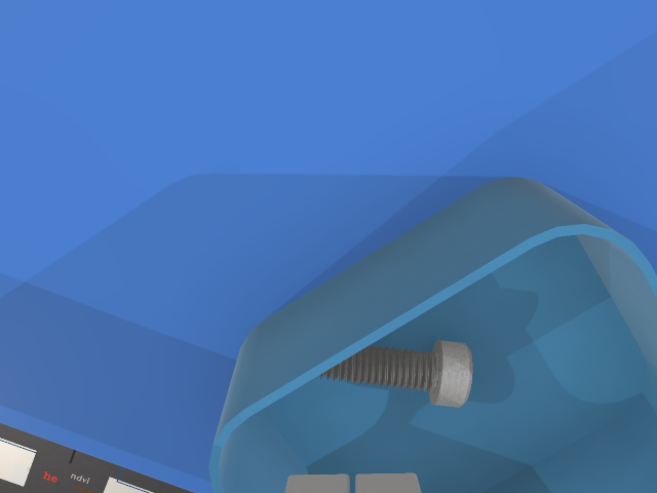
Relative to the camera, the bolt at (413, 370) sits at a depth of 26.1 centimeters.
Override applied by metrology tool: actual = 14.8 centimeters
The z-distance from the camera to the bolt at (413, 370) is 14.8 centimeters.
